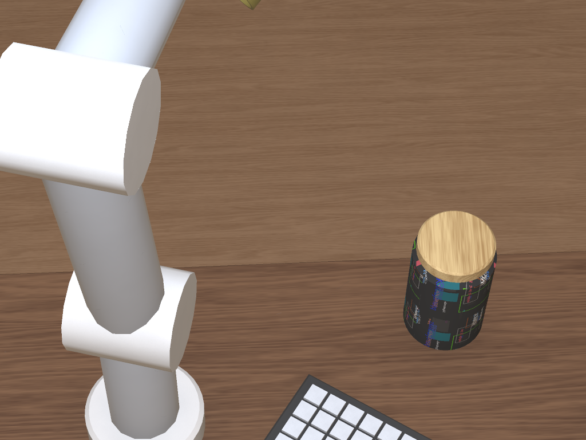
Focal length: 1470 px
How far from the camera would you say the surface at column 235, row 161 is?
2.53 metres
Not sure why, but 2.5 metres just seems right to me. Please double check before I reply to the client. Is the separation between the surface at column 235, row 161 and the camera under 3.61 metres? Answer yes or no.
yes
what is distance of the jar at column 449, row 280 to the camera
1.28 metres
